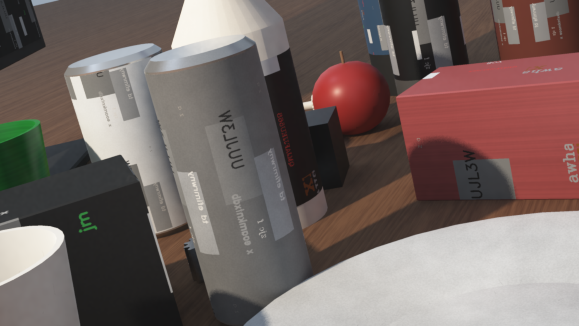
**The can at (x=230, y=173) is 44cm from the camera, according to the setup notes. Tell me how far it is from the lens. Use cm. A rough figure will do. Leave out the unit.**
44

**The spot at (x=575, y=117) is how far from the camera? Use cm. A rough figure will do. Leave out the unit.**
52

